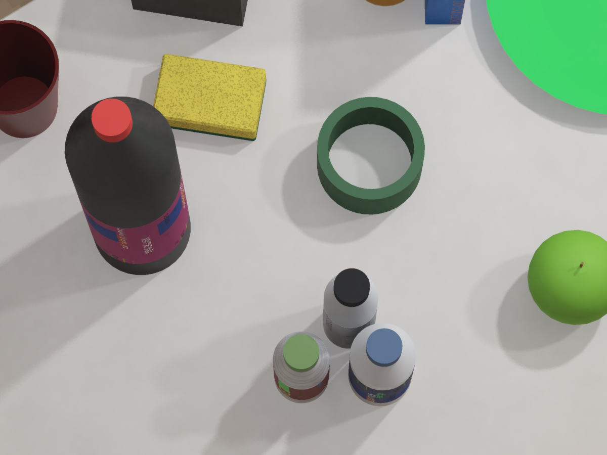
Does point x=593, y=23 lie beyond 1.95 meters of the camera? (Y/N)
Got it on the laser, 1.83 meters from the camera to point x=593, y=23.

N

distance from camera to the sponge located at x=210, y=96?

The depth is 1.79 meters.

